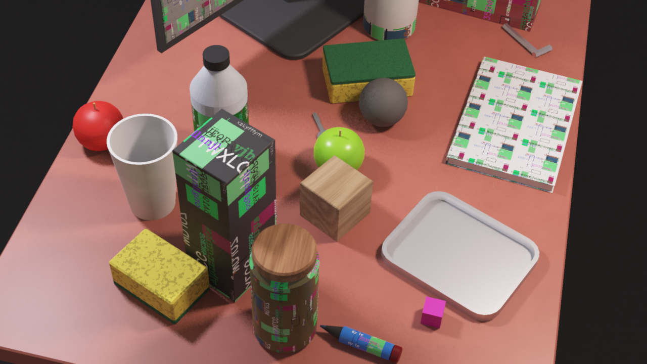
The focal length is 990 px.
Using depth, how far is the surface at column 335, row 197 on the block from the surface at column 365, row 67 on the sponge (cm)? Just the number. 24.2
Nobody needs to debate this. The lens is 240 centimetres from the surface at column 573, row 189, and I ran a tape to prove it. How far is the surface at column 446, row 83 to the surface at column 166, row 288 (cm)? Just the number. 50
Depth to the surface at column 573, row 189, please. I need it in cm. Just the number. 240
